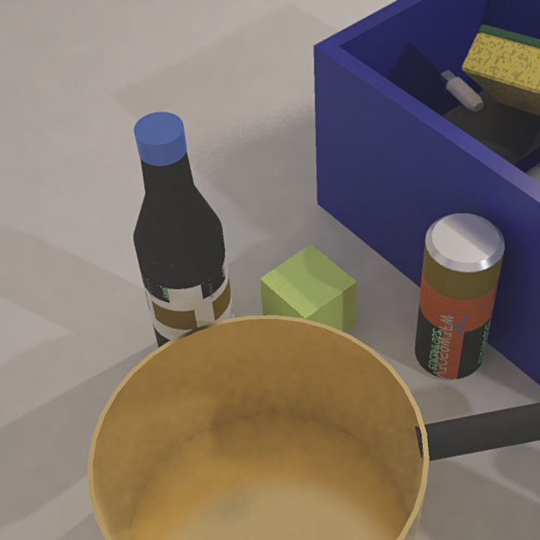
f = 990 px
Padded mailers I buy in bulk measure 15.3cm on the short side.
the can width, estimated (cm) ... 5
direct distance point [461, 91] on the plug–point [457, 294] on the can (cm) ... 20.4
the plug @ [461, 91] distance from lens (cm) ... 79.1
